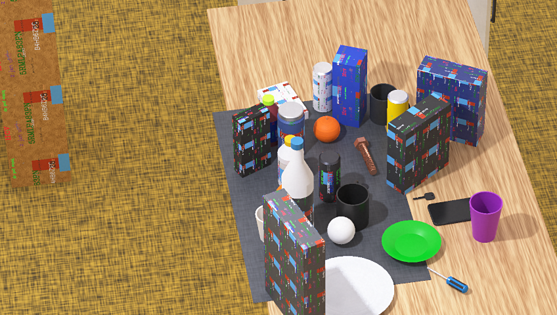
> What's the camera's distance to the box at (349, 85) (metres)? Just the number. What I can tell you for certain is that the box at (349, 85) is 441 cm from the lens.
4.41
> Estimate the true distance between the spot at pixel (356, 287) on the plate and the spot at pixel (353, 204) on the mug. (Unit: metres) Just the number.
0.21
